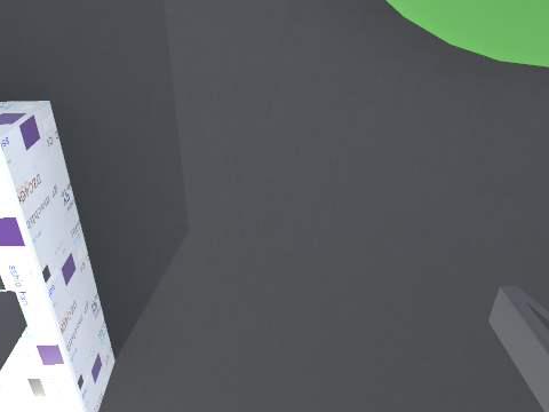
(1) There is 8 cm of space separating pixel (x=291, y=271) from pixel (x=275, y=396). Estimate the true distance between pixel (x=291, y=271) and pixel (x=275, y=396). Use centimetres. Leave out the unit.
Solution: 8
